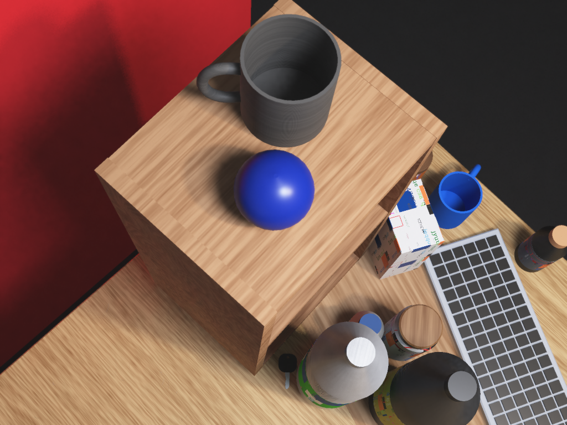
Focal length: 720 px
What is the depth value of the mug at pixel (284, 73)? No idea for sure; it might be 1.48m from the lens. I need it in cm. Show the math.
Actual size ~ 9.2 cm
Endpoints: (242, 44), (328, 112)
Size in pixels = sqrt((328 - 242)**2 + (112 - 44)**2) = 110 px
Depth = focal length * actual size / size in pixels = 720 * 9.2 / 110 = 60.2 cm
